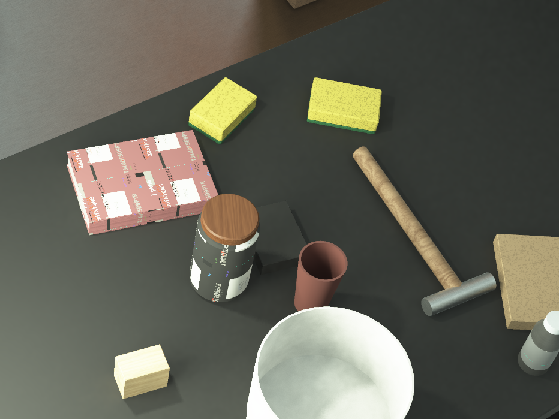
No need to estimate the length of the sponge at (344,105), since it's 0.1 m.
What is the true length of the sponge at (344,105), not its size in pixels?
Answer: The overall length of the sponge at (344,105) works out to 0.1 m.
